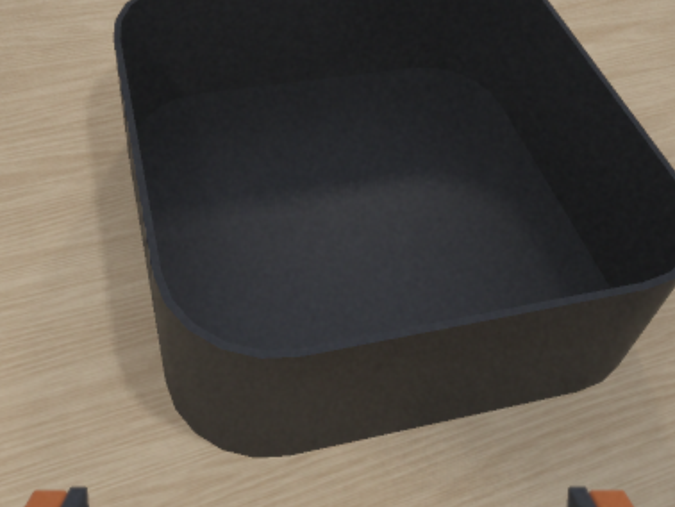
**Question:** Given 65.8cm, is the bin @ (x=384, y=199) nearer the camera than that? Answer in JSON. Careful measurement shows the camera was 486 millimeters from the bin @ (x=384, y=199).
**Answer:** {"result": true}

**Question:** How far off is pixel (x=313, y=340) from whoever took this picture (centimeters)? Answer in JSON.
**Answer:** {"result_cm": 42.3}

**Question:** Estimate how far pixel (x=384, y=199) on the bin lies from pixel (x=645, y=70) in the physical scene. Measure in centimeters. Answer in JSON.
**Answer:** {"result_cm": 24.2}

